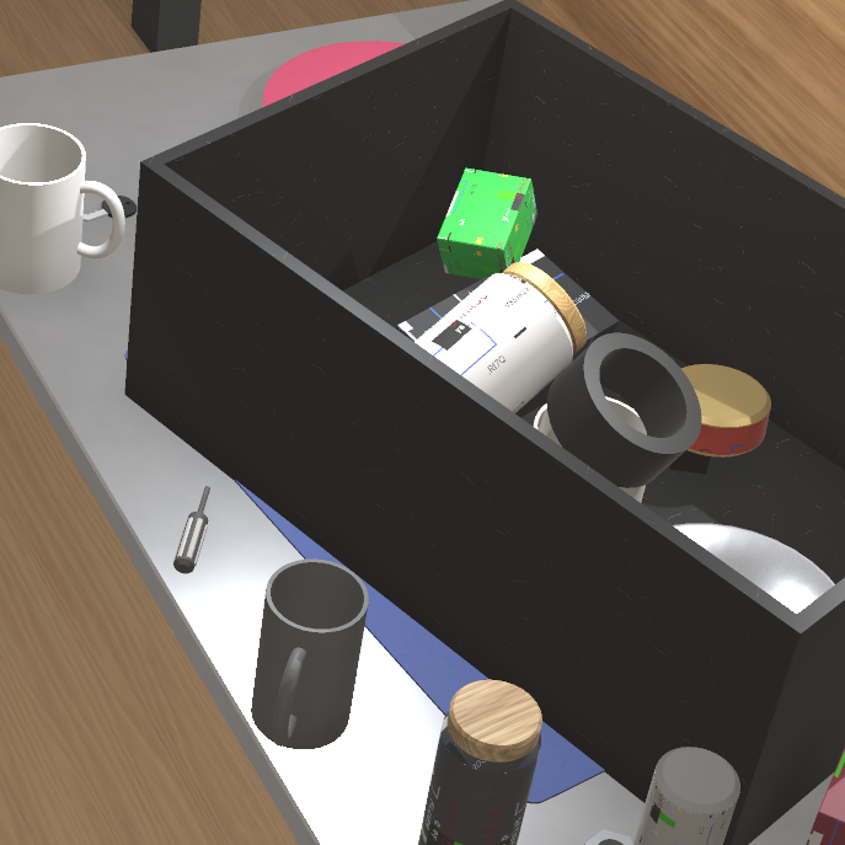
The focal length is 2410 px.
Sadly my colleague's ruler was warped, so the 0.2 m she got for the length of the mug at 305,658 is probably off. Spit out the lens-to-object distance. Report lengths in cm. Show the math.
Real size: about 12.9 cm
Endpoints: (295, 748), (322, 560)
Size in pixels = sqrt((322 - 295)^2 + (748 - 560)^2) = 190 px
Depth = focal length * real size / size in pixels = 2410 * 12.9 / 190 = 163.6 cm
